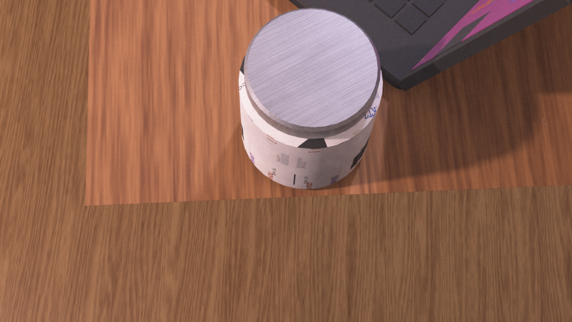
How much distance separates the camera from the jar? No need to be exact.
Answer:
51 cm
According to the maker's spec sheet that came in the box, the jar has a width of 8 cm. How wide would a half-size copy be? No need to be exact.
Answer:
4 cm
